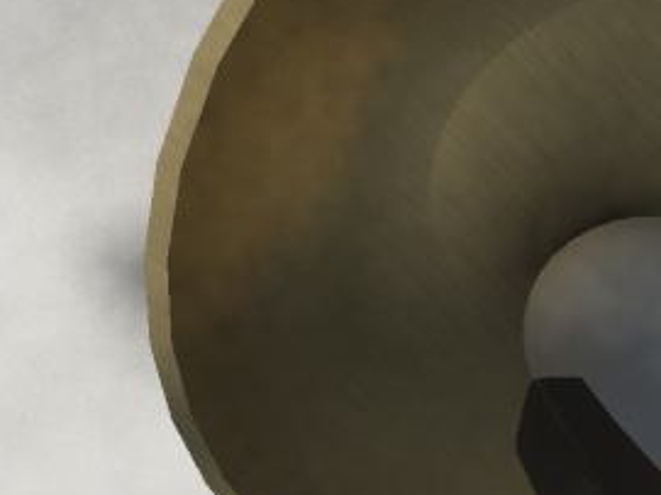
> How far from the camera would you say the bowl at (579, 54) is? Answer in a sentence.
The distance from the camera to the bowl at (579, 54) is 129 millimeters.
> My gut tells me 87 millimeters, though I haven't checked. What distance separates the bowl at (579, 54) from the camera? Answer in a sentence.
The camera sees the bowl at (579, 54) at a depth of 129 millimeters.
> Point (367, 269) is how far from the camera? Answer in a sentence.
The camera is separated from point (367, 269) by 142 millimeters.
